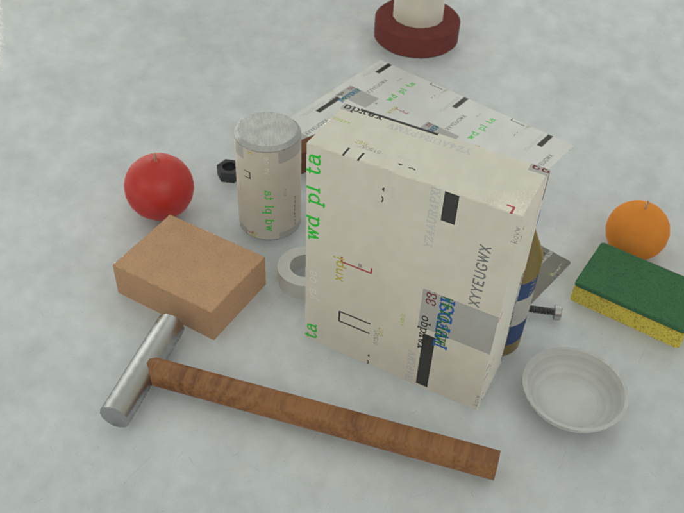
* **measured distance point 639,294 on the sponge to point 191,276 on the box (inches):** 16.9
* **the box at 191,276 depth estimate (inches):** 31.5
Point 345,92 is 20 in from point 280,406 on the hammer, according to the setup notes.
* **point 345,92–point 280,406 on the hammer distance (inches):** 20
